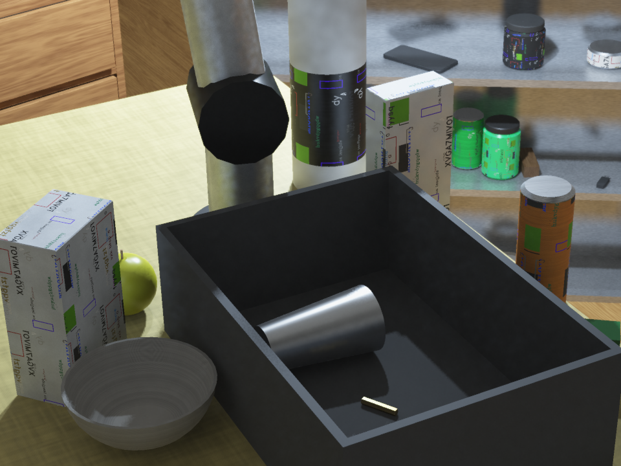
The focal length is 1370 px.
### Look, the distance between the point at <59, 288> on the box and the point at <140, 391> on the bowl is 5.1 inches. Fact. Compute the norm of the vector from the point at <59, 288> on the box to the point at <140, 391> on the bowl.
5.1 inches

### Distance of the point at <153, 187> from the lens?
about 61.3 inches

